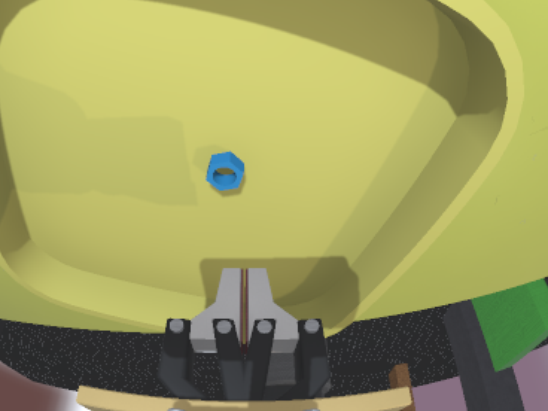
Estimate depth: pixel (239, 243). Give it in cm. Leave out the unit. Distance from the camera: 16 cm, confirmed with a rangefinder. 16
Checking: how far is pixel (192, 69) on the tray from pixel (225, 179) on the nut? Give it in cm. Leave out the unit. 4.5
